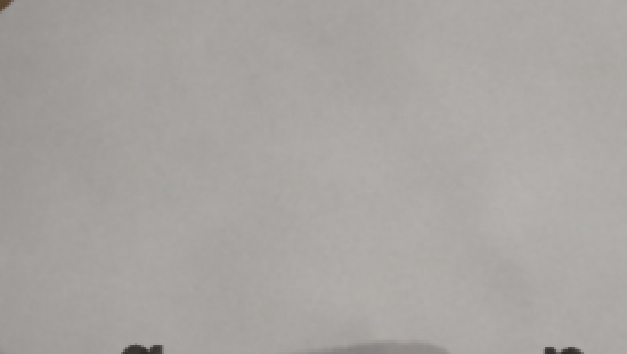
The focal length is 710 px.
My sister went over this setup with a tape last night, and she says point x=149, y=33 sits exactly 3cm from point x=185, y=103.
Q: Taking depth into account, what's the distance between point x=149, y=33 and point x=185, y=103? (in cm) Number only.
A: 3
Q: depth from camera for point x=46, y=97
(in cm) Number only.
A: 22.2
